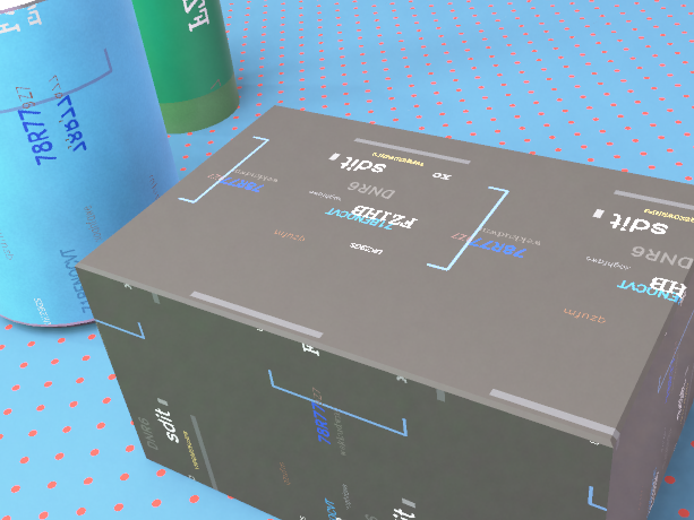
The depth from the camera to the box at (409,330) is 17 centimeters.
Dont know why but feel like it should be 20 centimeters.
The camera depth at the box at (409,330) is 17 centimeters.
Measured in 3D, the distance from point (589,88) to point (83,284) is 25.1 centimeters.
